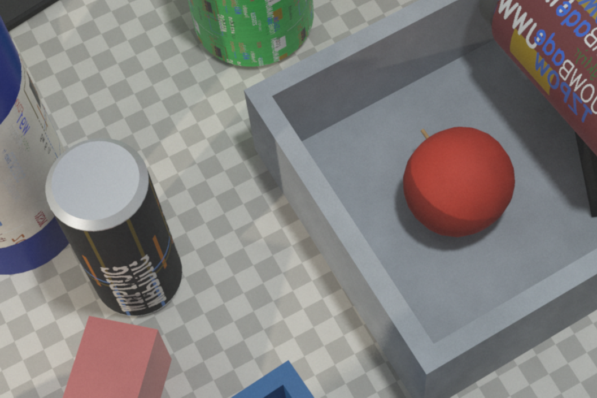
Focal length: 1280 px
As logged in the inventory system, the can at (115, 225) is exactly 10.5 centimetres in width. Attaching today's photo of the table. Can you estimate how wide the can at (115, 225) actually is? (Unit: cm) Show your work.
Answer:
True size ≈ 10.5 cm (given)
So the width is 10.5 cm.
